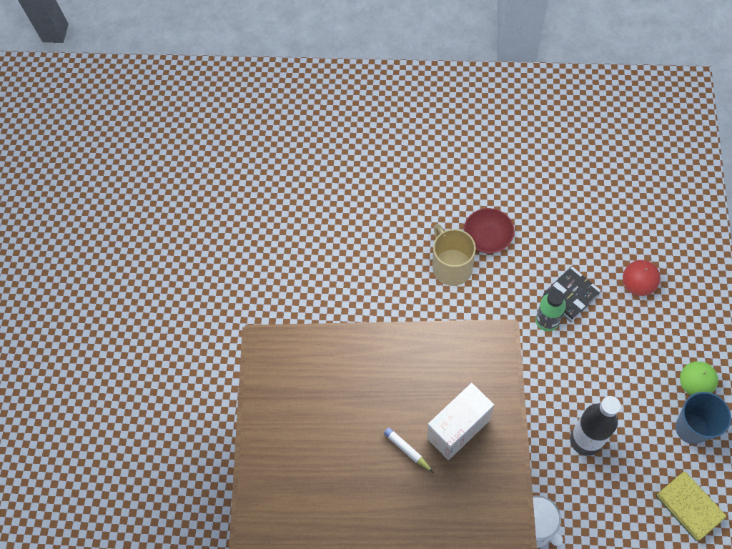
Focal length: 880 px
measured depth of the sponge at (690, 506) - 155.3 centimetres.
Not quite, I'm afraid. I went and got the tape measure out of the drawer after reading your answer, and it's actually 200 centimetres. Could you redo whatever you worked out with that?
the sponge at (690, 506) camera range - 200 centimetres.
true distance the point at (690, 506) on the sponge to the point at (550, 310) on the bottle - 54.3 centimetres.
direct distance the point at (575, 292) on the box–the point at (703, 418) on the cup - 42.6 centimetres.
